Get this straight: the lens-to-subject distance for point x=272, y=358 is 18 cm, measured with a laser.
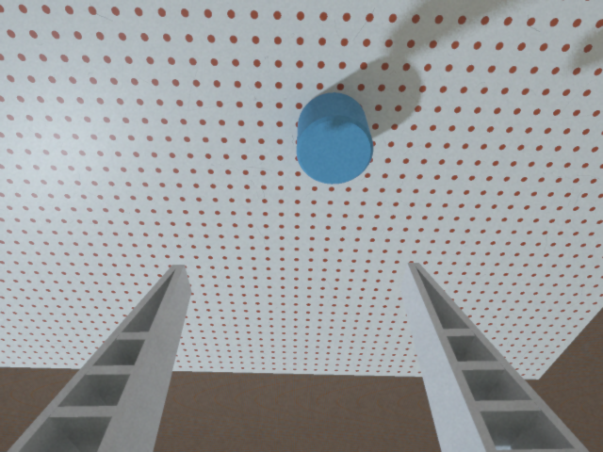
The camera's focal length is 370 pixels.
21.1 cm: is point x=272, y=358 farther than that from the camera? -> No
